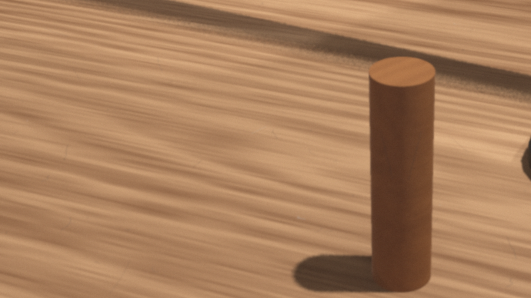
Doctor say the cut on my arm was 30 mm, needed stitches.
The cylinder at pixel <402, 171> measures 19 mm across.
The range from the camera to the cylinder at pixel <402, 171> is 305 mm.
